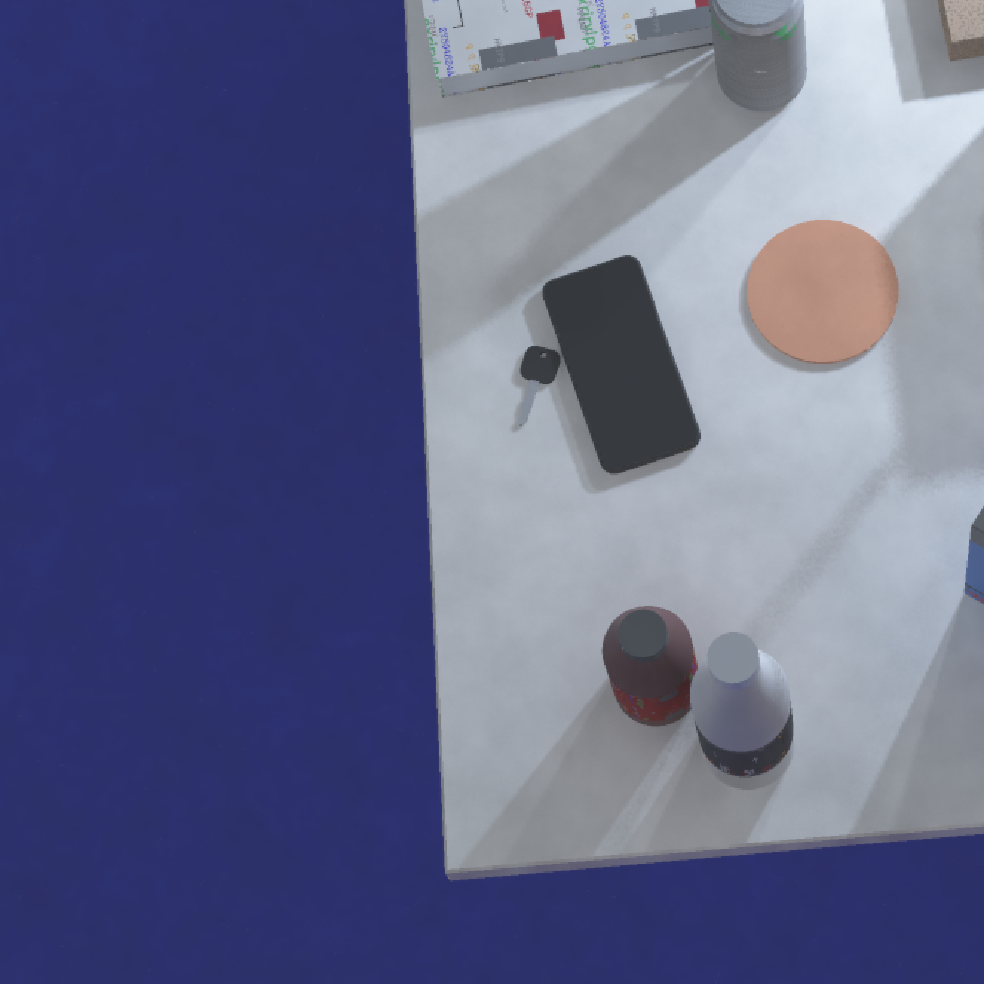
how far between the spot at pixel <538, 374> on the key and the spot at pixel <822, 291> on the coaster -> Close to 0.2 m.
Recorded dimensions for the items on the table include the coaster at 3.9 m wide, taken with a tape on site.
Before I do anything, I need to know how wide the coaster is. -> I think there's been a mix-up: it looks like 0.1 m, not 3.9 m.
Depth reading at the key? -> Estimated at 2.13 m.
